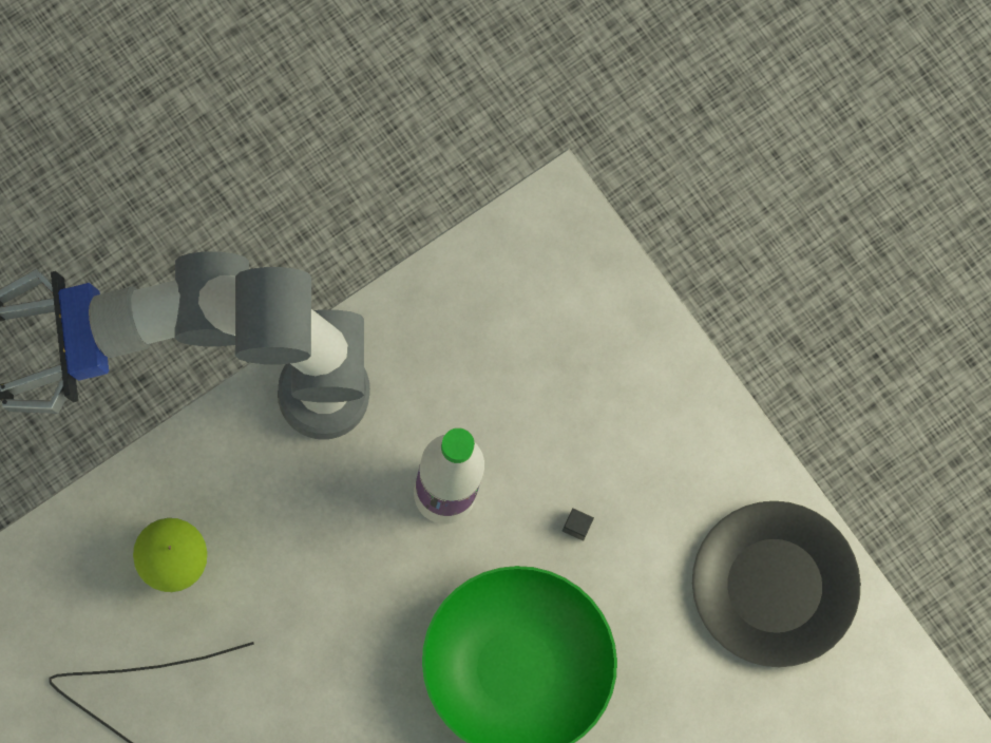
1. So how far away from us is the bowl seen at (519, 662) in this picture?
3.93 m.
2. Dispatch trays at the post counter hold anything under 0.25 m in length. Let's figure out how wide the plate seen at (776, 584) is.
0.16 m.
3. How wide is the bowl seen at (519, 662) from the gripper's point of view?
0.18 m.
